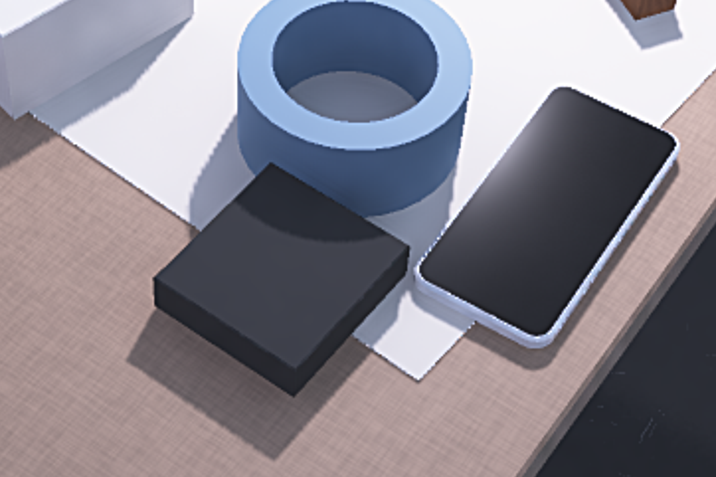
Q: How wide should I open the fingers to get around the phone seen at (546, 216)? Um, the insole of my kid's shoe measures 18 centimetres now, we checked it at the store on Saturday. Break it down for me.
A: Depth ~ 78.8 cm
Edges: (486, 171), (610, 256)
Span in the image = sqrt((610 - 486)**2 + (256 - 171)**2) = 150 px
Focal length ~ 1730 px
Physical span = depth * span in the image / focal length = 78.8 * 150 / 1730 = 6.8 cm
